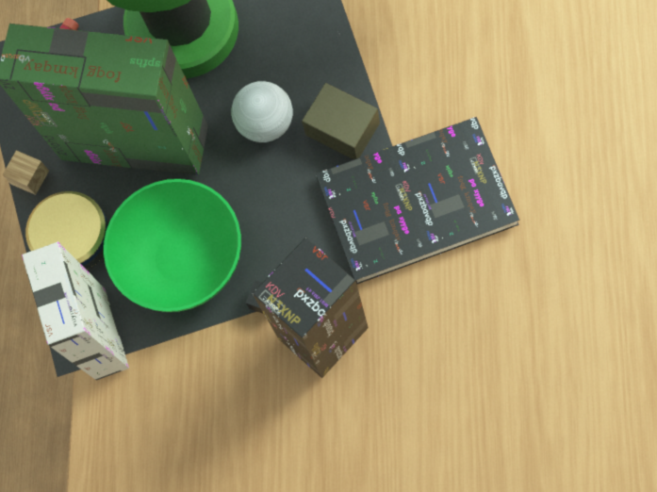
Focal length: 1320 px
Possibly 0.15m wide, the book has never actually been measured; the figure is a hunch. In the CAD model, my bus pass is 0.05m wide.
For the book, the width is 0.13m.
